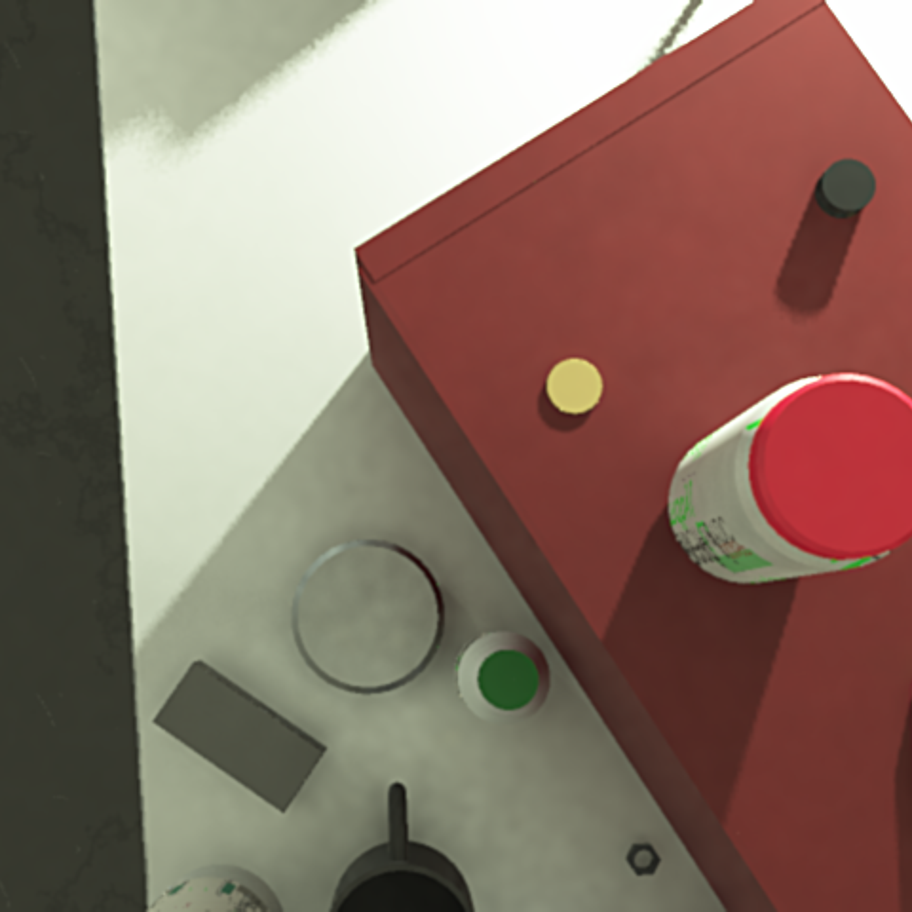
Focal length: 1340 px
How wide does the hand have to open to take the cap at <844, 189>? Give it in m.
0.026 m.

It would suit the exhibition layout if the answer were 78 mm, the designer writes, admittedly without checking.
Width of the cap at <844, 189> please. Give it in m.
0.026 m.

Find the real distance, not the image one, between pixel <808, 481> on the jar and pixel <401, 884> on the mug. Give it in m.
0.416 m.

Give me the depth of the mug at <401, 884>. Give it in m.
0.746 m.

